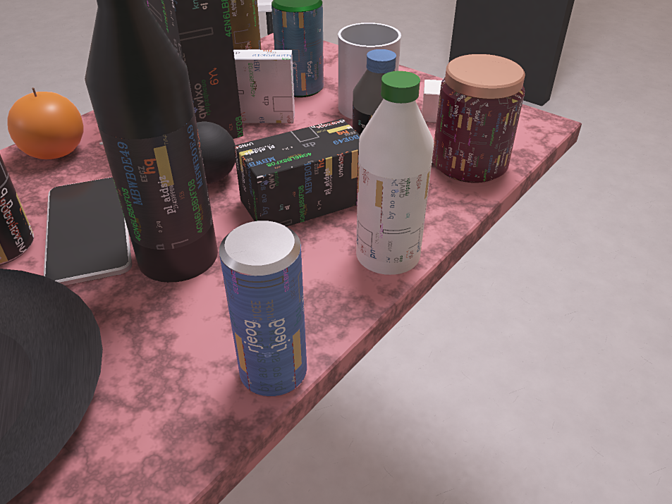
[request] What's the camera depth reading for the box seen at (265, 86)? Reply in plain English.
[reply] Seen from the camera, the box seen at (265, 86) lies at a depth of 748 mm.
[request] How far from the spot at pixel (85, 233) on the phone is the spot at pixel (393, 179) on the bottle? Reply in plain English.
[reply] From the spot at pixel (393, 179) on the bottle to the spot at pixel (85, 233) on the phone it is 314 mm.
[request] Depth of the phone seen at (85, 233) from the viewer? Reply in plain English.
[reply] The camera is separated from the phone seen at (85, 233) by 598 mm.
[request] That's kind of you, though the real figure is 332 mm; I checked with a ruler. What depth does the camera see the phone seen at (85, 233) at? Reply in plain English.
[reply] The distance between the lens and the phone seen at (85, 233) is 332 mm.
